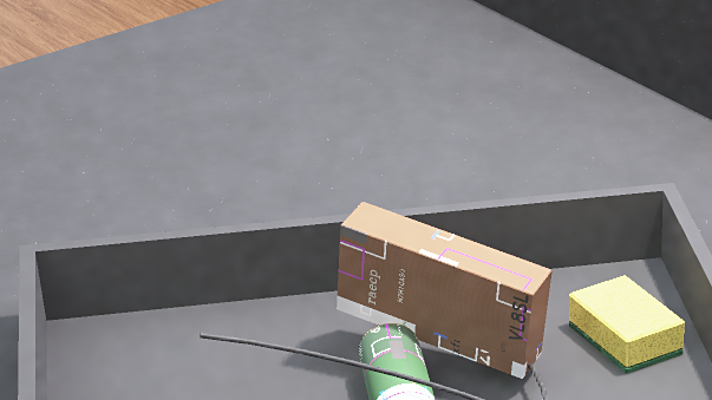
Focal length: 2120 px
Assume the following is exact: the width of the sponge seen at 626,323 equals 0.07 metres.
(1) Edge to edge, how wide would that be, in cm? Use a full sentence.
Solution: The width of the sponge seen at 626,323 is 7 centimeters.
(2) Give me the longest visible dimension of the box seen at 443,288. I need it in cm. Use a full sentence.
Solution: The longest visible dimension of the box seen at 443,288 is 19 centimeters.
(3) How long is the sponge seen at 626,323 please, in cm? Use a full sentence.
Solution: The span of the sponge seen at 626,323 along its longest direction is 10 centimeters.
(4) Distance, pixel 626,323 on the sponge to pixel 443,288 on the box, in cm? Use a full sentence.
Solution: The vector from pixel 626,323 on the sponge to pixel 443,288 on the box has a length of 17 centimeters.
